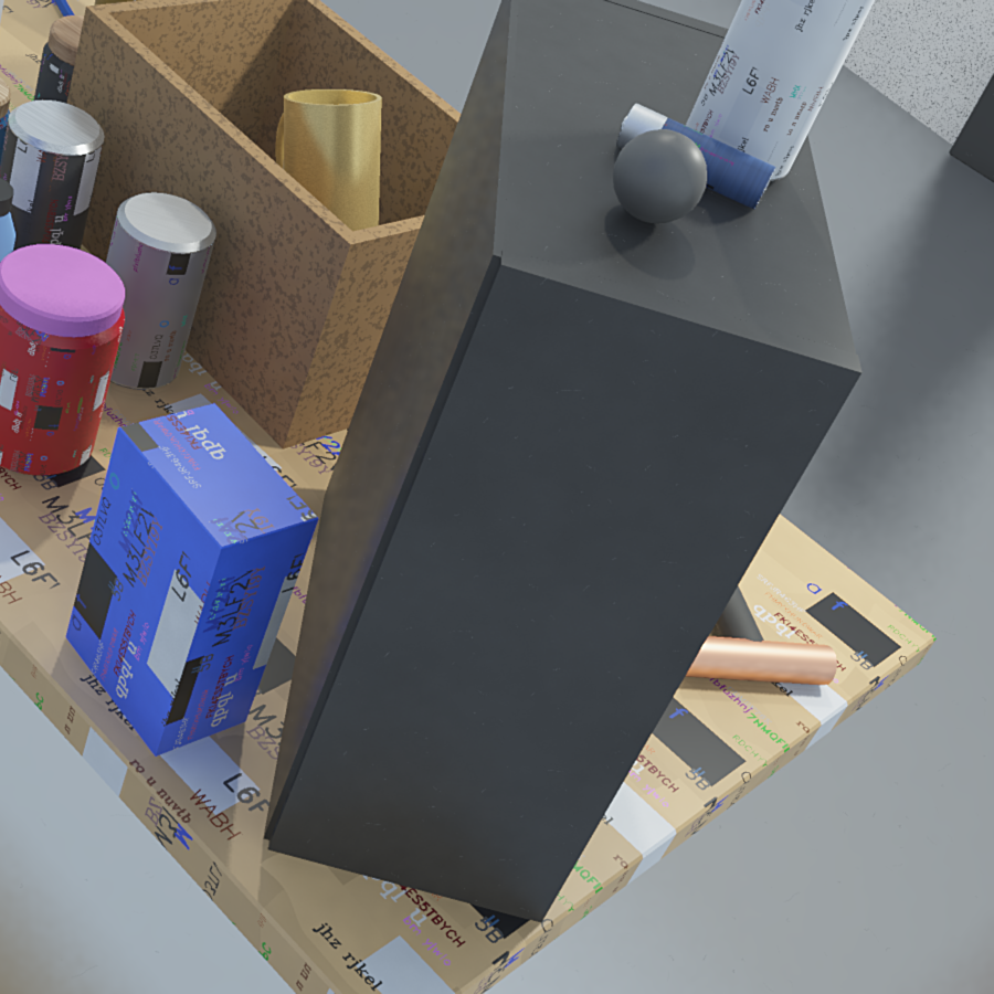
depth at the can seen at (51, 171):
1197 millimeters
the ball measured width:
39 millimeters
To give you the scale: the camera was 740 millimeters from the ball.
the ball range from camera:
740 millimeters
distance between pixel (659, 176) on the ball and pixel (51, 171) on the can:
569 millimeters
